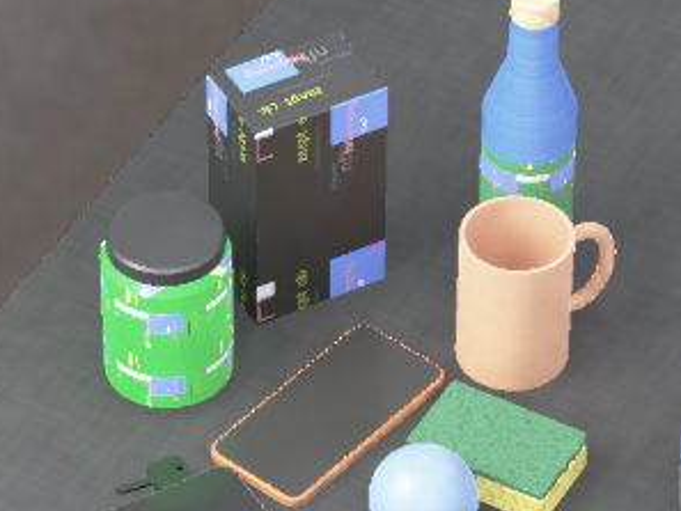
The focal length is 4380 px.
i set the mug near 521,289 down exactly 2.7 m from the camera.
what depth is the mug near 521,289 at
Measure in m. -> 2.7
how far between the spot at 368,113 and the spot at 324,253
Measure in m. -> 0.11
